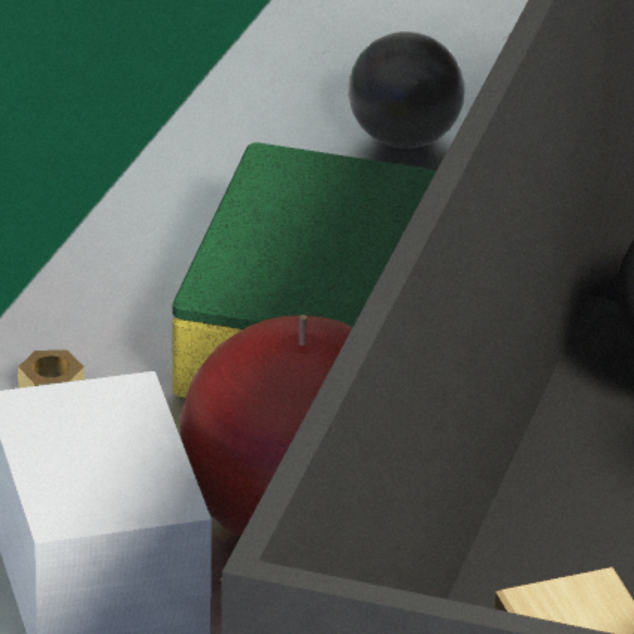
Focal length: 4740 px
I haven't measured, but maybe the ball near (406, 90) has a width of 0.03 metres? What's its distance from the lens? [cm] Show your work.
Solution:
Physical size ~ 4.2 cm
Endpoints: (351, 108), (460, 72)
Size in the image = sqrt((460 - 351)**2 + (108 - 72)**2) = 115 px
Distance from the camera = focal length * physical size / size in the image = 4740 * 4.2 / 115 = 173.1 cm
